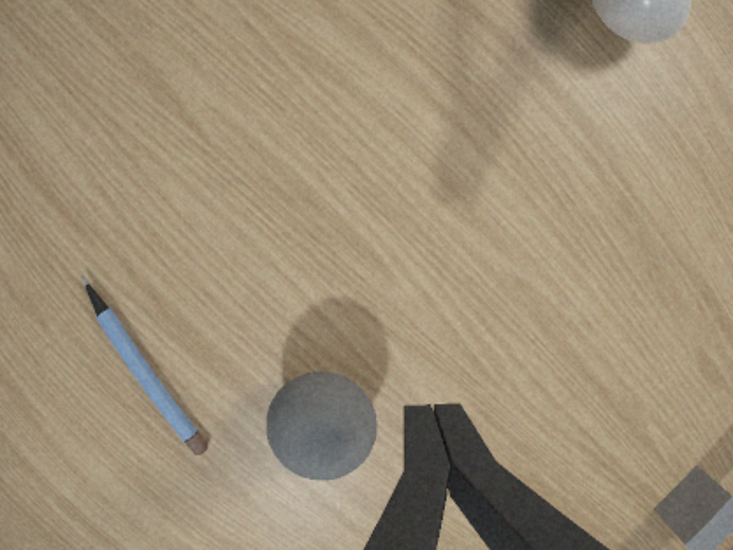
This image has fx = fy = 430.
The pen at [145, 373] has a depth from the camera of 6.7 in.
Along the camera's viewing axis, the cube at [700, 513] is 6.5 in out.
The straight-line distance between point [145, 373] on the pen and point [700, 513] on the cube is 11.9 in.
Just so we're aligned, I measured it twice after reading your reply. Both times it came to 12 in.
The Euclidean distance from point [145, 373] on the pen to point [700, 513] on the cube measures 12 in.
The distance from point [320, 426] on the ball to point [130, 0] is 8 in.
